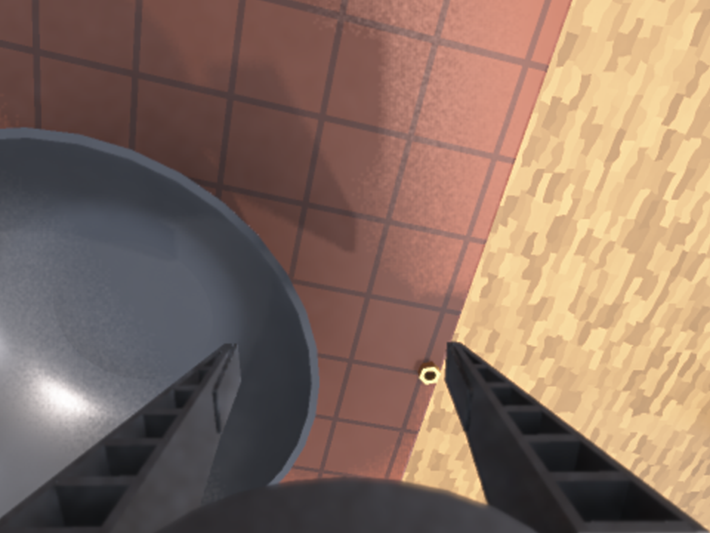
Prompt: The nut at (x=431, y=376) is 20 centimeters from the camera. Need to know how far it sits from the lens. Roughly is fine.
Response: 20 centimeters

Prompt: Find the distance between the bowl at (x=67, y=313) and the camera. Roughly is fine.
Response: 18 centimeters

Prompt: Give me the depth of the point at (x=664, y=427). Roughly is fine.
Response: 100 centimeters

